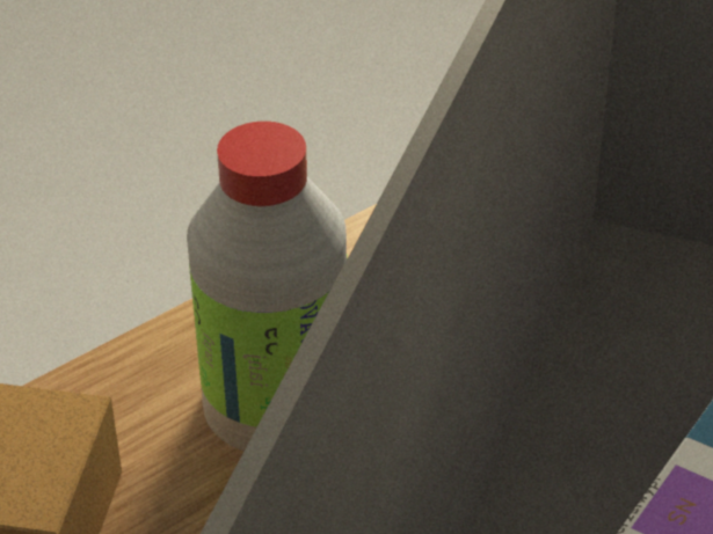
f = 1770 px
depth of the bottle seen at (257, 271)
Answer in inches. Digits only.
23
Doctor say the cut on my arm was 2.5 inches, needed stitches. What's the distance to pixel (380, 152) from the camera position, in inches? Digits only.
70
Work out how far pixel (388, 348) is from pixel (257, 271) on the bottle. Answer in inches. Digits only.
6
